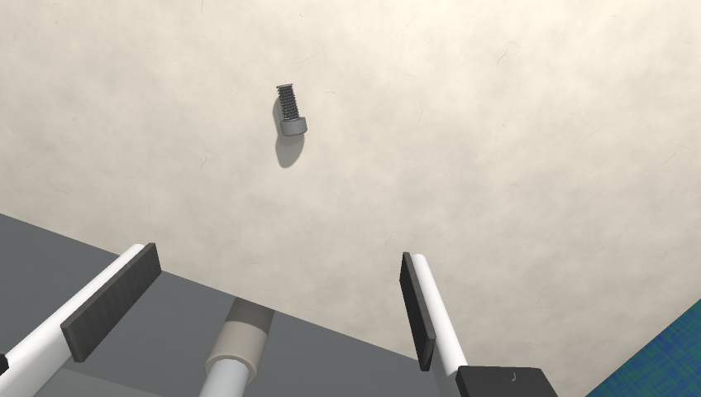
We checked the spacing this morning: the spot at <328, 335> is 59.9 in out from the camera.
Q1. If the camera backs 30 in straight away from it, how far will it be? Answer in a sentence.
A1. It works out to 89.9 in.

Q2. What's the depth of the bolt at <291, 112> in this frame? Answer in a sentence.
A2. The bolt at <291, 112> has a depth from the camera of 14.5 in.

